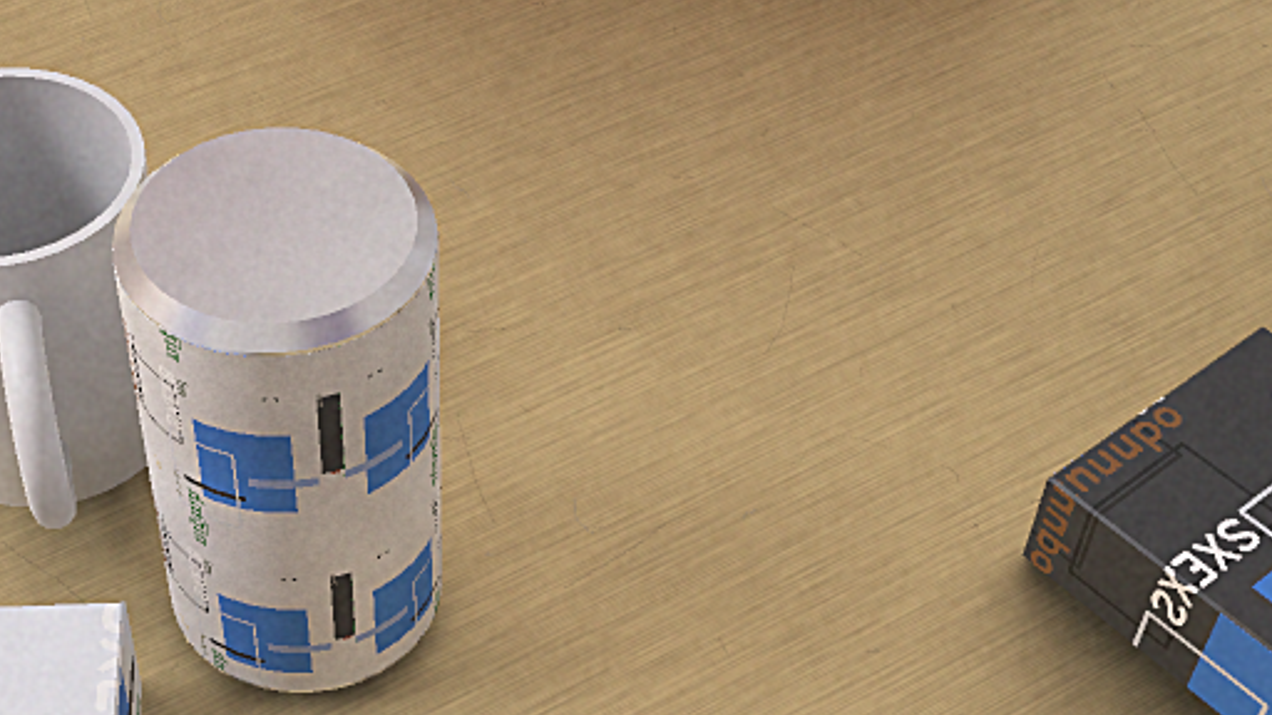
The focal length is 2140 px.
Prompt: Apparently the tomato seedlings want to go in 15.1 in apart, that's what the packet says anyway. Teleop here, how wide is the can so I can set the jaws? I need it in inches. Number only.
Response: 2.5

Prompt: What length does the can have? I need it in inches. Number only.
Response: 5.2

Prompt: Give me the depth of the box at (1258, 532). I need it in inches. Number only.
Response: 19.7

